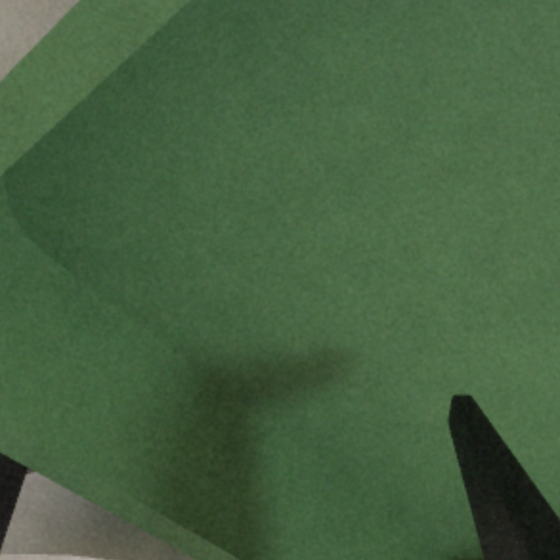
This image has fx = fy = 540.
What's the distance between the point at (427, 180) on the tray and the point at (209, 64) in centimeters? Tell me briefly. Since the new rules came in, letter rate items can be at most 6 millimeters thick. About 4.3 cm apart.
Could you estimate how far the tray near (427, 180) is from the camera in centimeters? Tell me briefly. Roughly 9.6 cm from the viewpoint.
